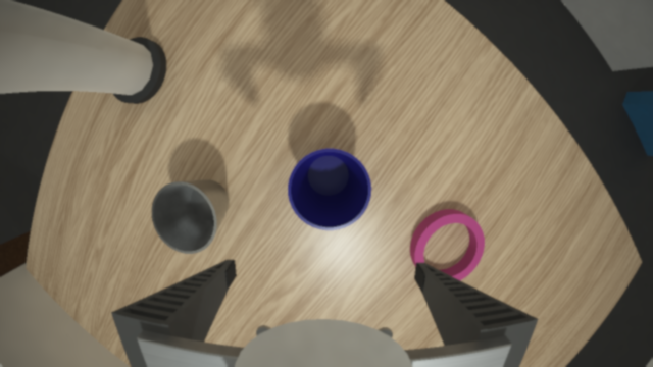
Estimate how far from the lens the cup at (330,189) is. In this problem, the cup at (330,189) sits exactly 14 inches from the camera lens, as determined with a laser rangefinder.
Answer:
It's 14 inches away.
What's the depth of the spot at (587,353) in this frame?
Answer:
That's 57.8 inches.
